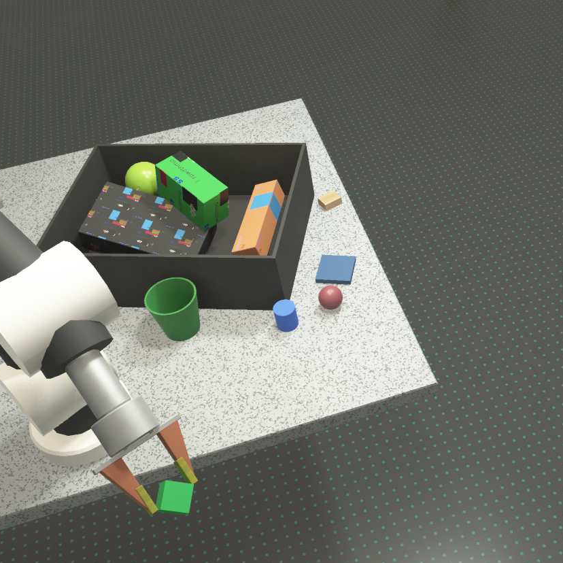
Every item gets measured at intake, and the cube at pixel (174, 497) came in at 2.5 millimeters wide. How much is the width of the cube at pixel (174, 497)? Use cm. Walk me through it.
2.5 millimeters can't be right, so I'll go by the picture.
Distance from the camera ≈ 84.7 cm
Edge pixels: (157, 495), (190, 500)
Apparent size = √((190 - 157)² + (500 - 495)²) = 33 px
Focal length ≈ 750 px
Real size = distance from the camera × apparent size / focal length = 84.7 × 33 / 750 = 3.7 cm
